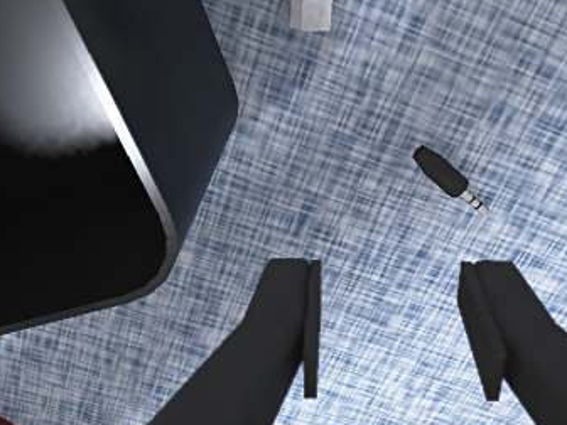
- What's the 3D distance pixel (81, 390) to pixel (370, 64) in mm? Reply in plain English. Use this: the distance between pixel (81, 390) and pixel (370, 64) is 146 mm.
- The stated value is 146 mm.
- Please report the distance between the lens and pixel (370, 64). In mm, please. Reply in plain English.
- It's 148 mm away.
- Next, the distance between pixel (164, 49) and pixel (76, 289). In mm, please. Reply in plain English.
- Straight line: 47 mm.
